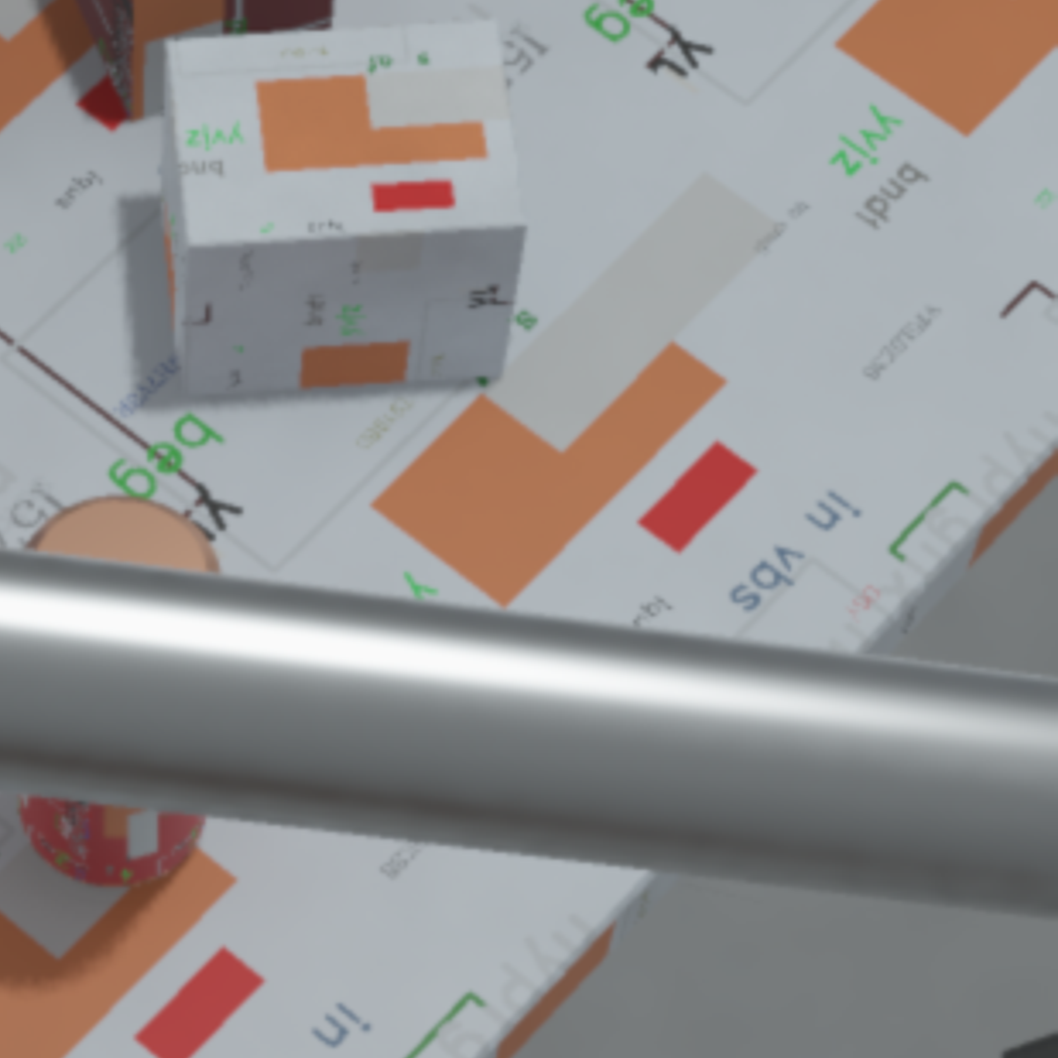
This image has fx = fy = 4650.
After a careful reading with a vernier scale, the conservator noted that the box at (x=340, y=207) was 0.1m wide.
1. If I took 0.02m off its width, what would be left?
0.08m
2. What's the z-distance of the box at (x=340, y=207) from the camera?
1.25m
